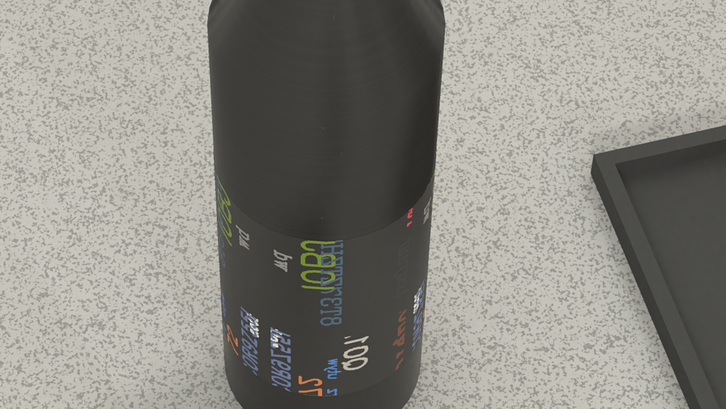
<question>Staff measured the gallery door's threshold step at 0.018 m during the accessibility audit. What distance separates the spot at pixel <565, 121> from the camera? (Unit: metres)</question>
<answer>1.168 m</answer>
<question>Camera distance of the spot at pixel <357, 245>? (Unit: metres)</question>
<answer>0.942 m</answer>
